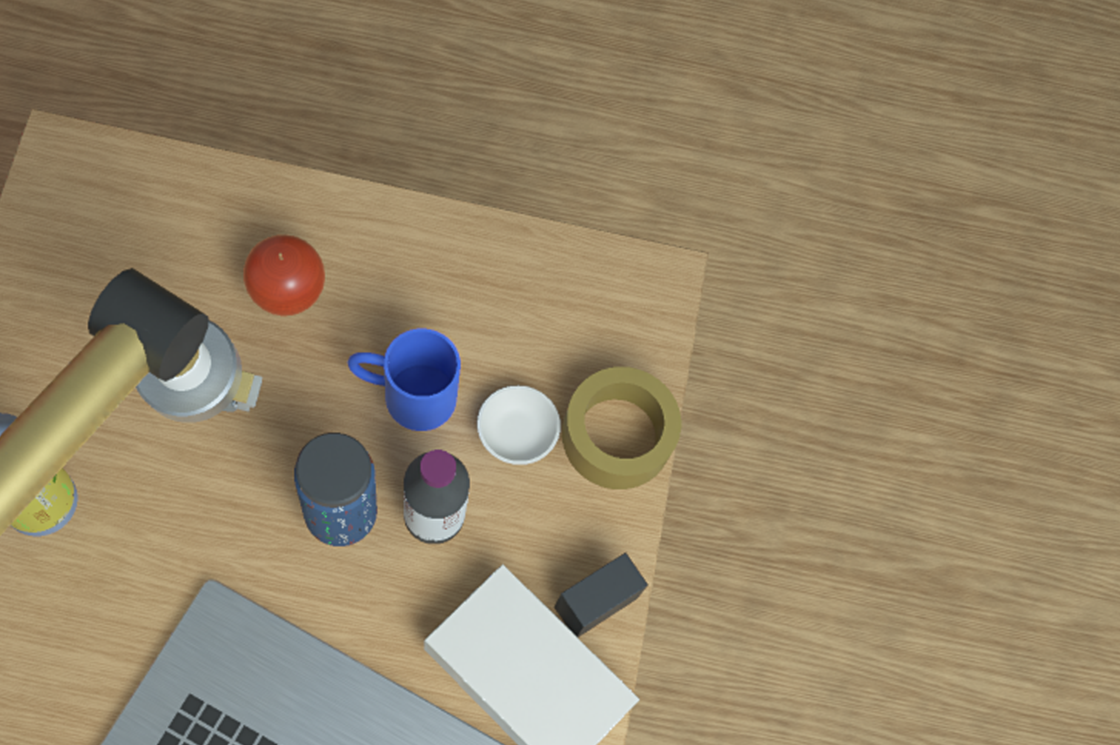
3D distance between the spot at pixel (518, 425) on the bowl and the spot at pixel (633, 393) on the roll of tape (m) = 0.116
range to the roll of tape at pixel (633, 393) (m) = 1.347
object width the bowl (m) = 0.079
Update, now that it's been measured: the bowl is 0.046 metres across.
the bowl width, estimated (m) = 0.046
